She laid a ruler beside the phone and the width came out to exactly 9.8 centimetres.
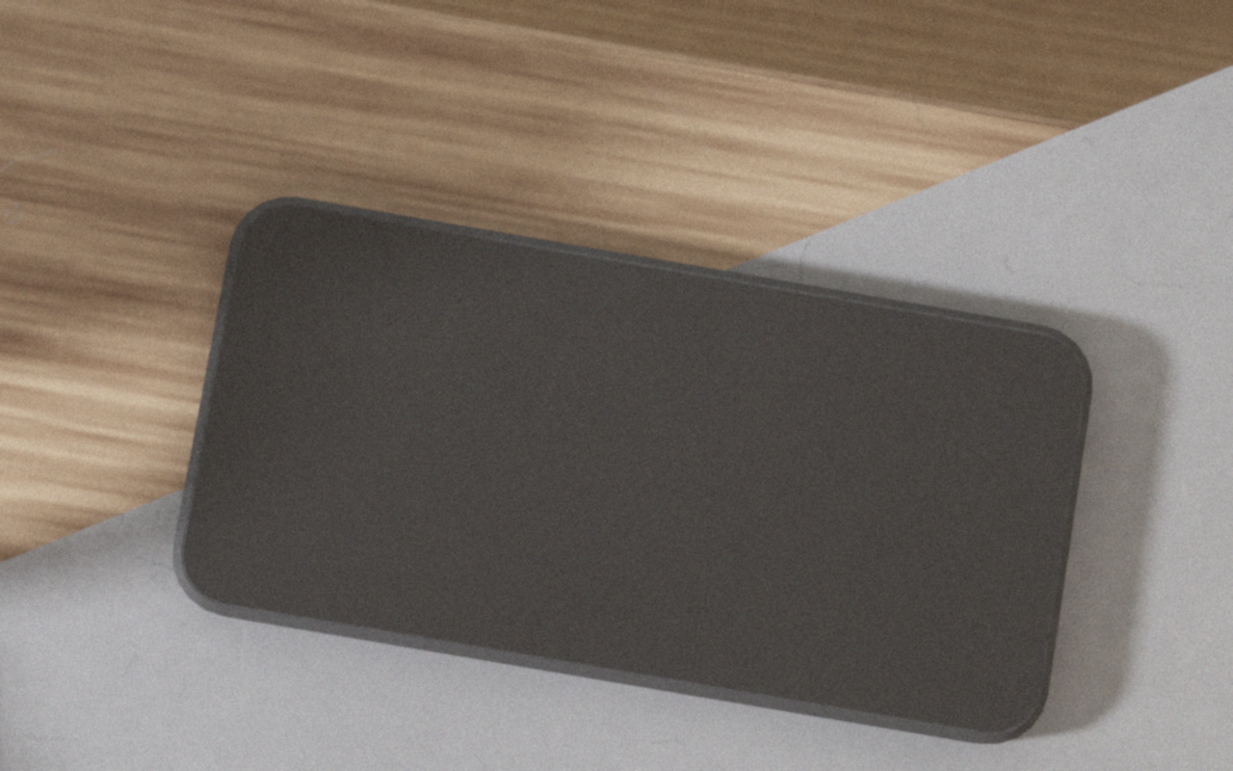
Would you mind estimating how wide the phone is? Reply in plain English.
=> You said it's 9.8 centimetres.
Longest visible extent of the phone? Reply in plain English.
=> 20.2 centimetres.
